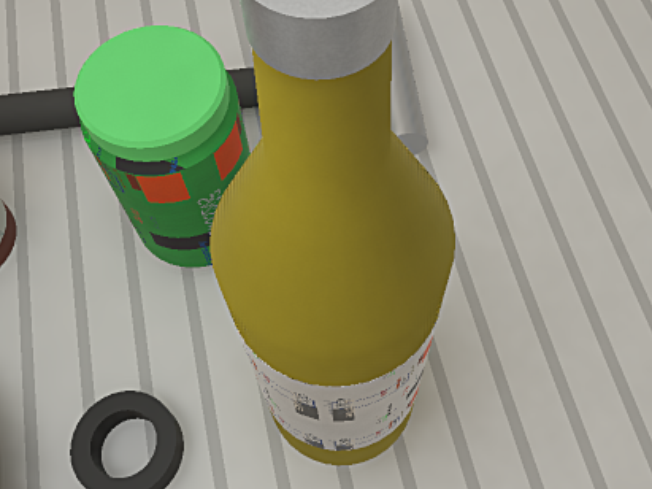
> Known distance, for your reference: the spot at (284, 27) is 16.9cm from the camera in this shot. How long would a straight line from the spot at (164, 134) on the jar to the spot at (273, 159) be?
It comes to 20.1cm.
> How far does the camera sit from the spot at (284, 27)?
The camera is 16.9cm from the spot at (284, 27).
